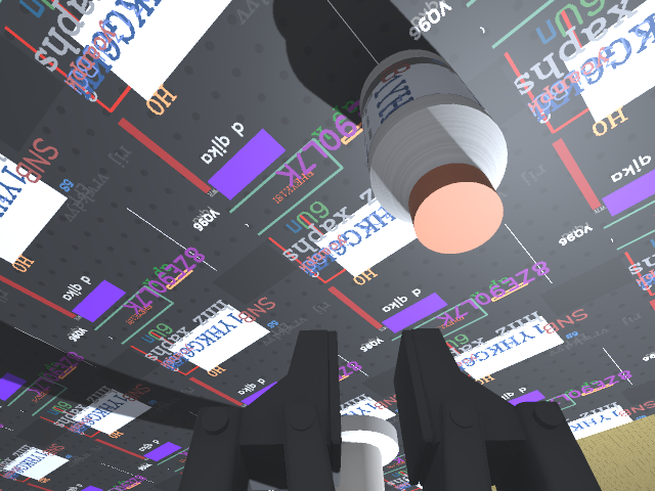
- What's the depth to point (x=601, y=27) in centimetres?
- 20.8 cm from the camera.
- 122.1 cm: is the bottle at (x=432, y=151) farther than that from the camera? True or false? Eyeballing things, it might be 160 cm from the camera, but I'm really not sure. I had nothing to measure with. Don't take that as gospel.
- False.
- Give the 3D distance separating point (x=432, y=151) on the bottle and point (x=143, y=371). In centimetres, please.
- Straight line: 35.7 cm.
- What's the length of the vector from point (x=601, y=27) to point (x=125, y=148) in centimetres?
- That's roughly 26.7 cm.
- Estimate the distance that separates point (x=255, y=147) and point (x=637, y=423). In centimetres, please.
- I'd say 249 cm.
